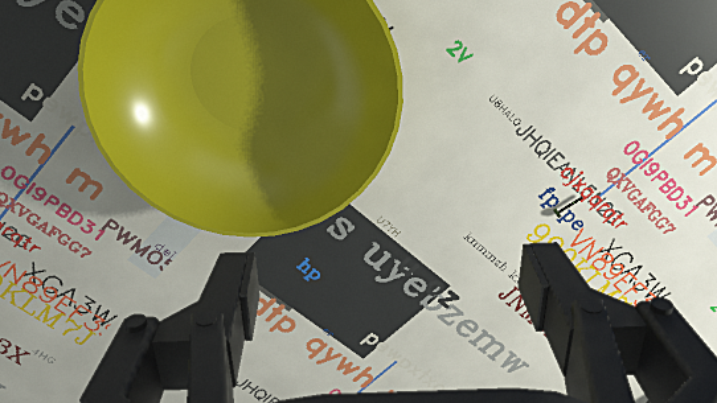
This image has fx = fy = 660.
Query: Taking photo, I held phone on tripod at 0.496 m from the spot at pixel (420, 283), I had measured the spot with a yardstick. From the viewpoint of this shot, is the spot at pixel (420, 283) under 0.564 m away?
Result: Yes.
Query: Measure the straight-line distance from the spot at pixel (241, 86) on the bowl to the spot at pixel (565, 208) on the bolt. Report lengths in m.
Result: 0.238
